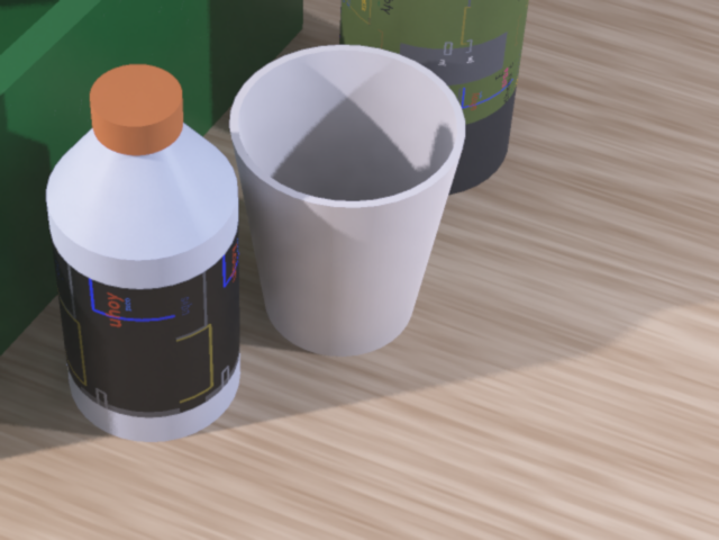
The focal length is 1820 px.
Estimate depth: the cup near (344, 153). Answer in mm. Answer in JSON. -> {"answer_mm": 718}
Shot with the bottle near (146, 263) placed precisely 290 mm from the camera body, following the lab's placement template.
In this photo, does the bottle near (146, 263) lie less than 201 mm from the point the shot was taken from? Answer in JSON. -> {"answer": false}
